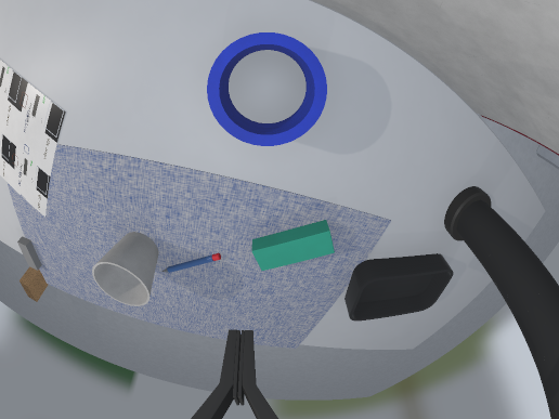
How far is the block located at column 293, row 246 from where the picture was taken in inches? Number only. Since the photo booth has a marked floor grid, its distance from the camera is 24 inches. 24
